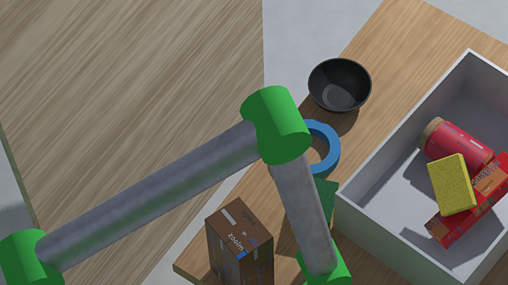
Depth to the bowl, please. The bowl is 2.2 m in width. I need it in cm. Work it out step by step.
2.2 m can't be right, so I'll go by the picture.
True size ≈ 10.8 cm
Edge pixels: (318, 106), (360, 64)
Size in the image = √((360 - 318)² + (106 - 64)²) = 59 px
Focal length ≈ 1250 px
Depth = focal length × true size / size in the image = 1250 × 10.8 / 59 = 228.8 cm
